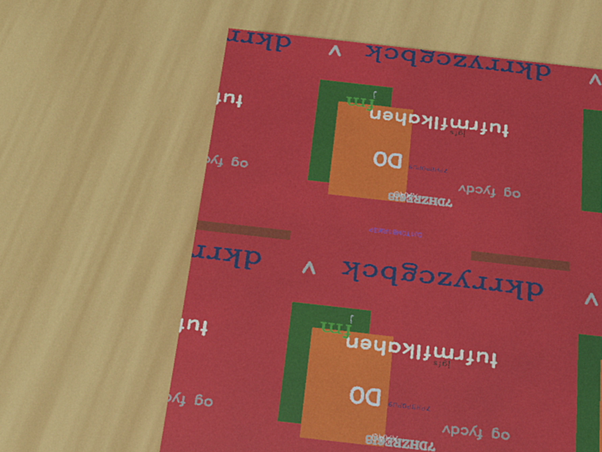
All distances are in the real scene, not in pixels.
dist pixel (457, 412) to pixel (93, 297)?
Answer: around 11.9cm
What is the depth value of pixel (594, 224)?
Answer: around 60.8cm
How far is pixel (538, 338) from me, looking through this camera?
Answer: around 58.3cm
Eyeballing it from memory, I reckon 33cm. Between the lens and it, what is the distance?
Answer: around 58.3cm
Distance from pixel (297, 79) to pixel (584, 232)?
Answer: around 10.8cm
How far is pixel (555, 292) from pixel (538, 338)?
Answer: around 1.8cm
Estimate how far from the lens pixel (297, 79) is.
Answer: around 63.6cm
